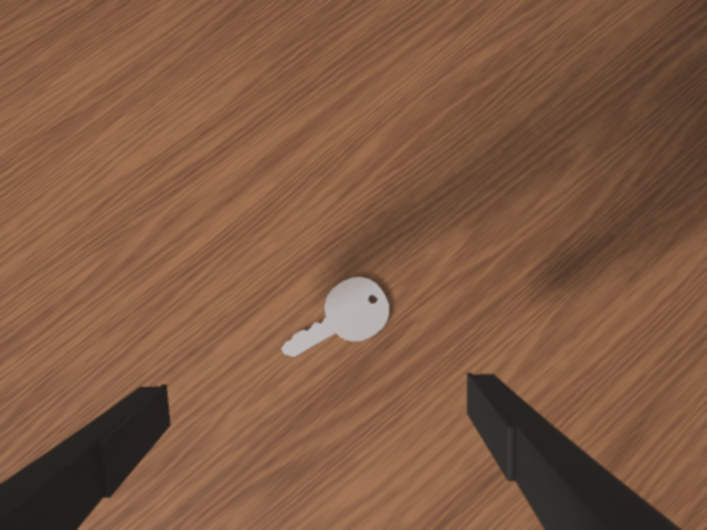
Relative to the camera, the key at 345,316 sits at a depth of 0.172 metres.
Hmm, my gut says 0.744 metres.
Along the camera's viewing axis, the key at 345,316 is 0.172 metres out.
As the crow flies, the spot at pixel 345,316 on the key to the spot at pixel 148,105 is 0.151 metres.
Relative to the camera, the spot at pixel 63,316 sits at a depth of 0.185 metres.
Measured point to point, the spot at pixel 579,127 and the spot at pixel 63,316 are 0.25 metres apart.
